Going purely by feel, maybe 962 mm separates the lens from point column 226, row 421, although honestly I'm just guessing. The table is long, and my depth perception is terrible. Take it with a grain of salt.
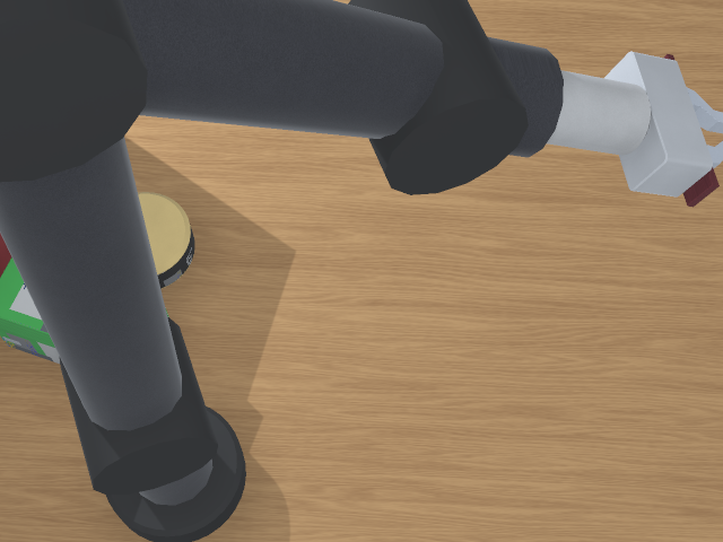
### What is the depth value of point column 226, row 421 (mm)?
About 862 mm from the camera.

